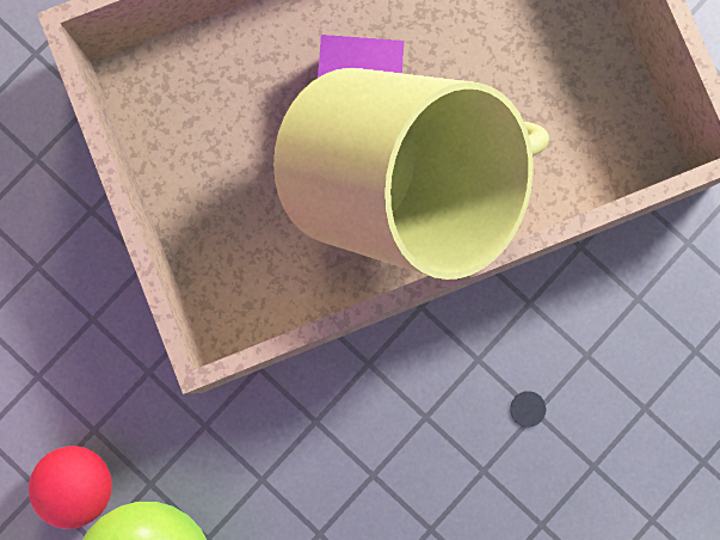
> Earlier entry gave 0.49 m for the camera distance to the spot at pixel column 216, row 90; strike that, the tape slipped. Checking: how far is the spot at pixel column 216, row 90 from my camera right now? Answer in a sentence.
Seen from the camera, the spot at pixel column 216, row 90 lies at a depth of 0.657 m.
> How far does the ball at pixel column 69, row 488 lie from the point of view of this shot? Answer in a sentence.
The camera is separated from the ball at pixel column 69, row 488 by 0.598 m.
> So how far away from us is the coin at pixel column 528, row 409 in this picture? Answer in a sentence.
The distance between the lens and the coin at pixel column 528, row 409 is 0.643 m.
